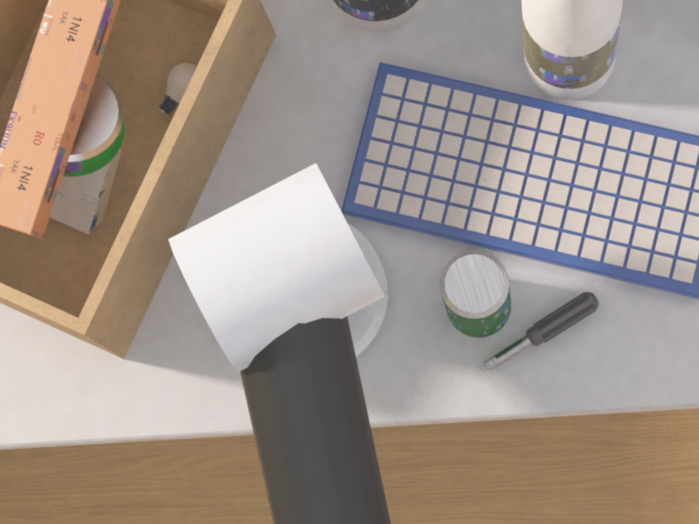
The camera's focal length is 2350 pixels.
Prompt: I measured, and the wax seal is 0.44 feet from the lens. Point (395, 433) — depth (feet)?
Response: Approx. 8.6 feet.

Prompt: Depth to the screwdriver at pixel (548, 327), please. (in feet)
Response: Approx. 6.2 feet.

